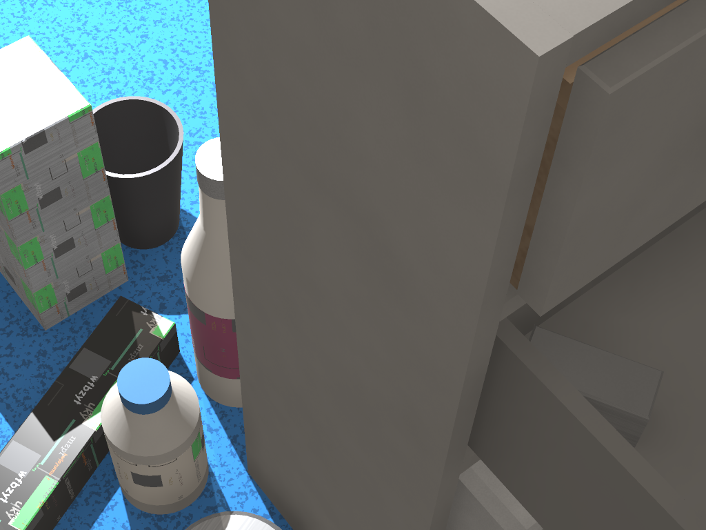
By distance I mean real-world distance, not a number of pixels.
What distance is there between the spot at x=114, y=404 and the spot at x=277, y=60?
about 34 centimetres
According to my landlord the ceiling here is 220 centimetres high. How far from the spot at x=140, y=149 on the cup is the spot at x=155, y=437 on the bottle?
about 25.8 centimetres
